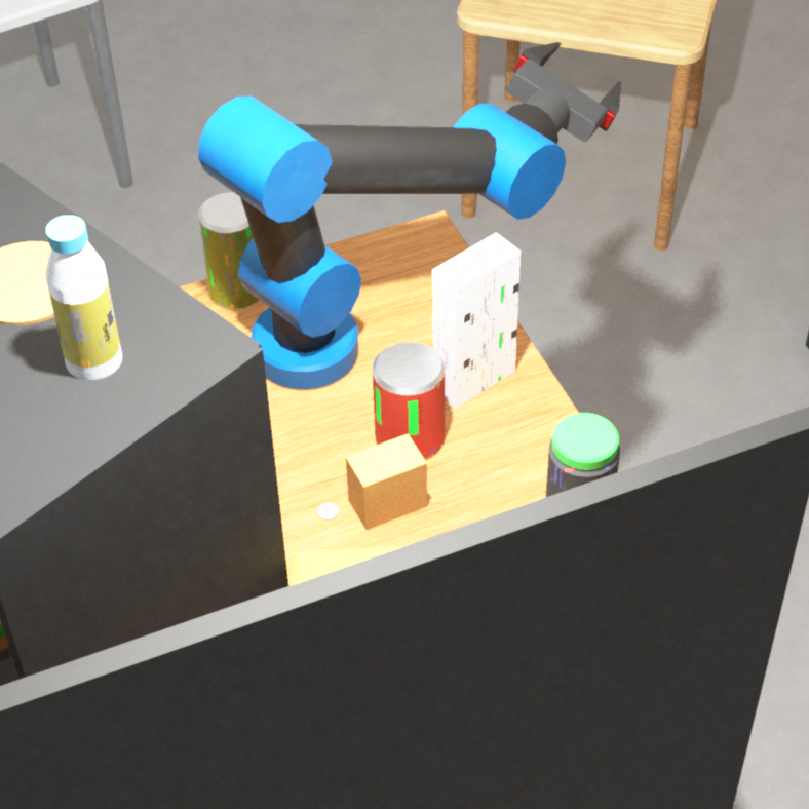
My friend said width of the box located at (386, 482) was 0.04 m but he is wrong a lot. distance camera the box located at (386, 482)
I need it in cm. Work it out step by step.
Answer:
Physical span: about 8.5 cm
Edges: (348, 496), (426, 466)
Apparent span = sqrt((426 - 348)^2 + (496 - 466)^2) = 84 px
Focal length: about 1720 px
Depth = focal length * physical span / apparent span = 1720 * 8.5 / 84 = 174.0 cm
